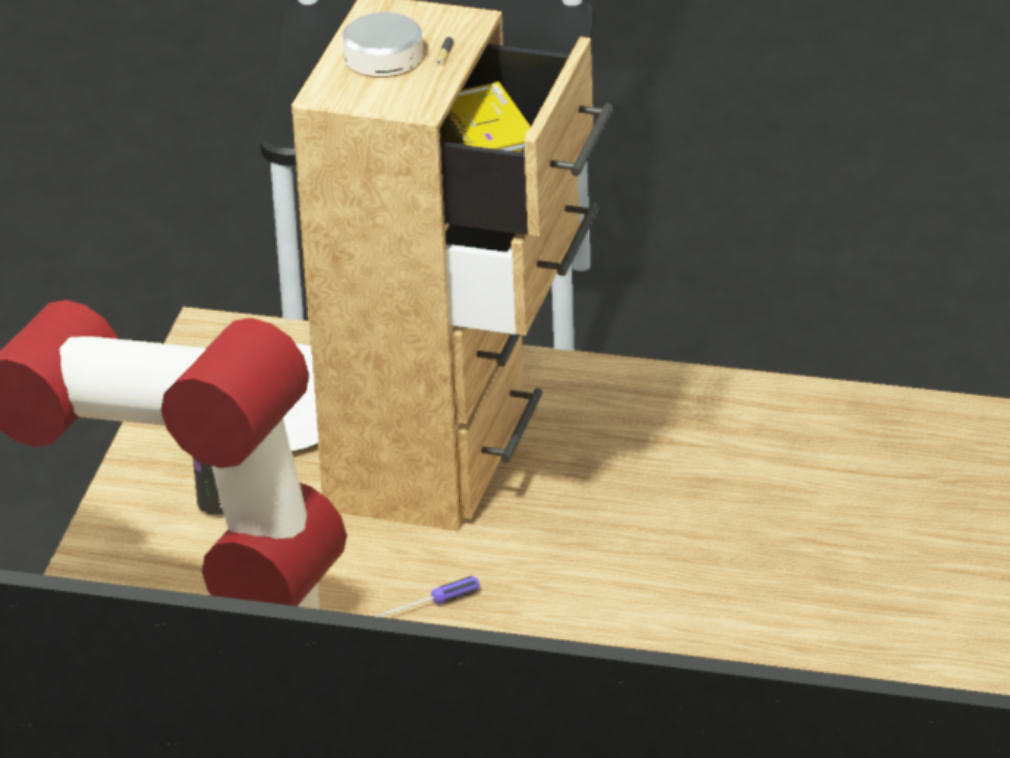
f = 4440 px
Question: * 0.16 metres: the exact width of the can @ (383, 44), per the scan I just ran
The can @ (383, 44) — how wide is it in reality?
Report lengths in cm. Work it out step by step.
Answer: Physical span ≈ 16.0 cm (from the question)
No estimate is needed, so the answer is 16.0 cm.
